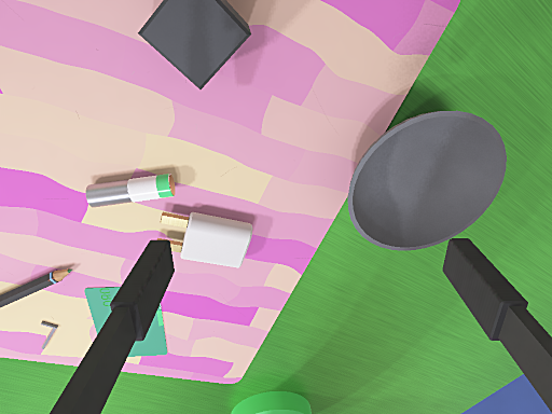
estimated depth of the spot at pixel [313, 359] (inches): 14.2
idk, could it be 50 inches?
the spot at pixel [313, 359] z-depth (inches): 14.2
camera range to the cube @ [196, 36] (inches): 6.2
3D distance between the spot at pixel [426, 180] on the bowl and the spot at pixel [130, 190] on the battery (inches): 7.6
